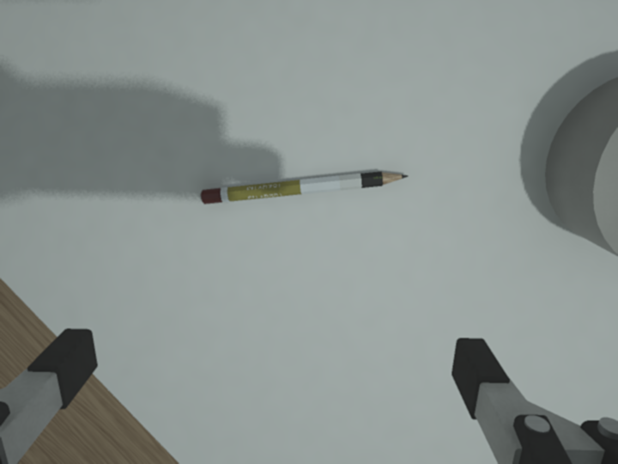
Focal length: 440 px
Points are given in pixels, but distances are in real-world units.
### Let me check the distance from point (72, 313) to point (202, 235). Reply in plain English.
The vector from point (72, 313) to point (202, 235) has a length of 4.2 in.

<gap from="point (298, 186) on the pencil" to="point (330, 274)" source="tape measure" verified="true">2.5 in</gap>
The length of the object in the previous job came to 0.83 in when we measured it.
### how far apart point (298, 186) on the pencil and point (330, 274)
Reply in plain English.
Between point (298, 186) on the pencil and point (330, 274), the distance is 2.5 in.

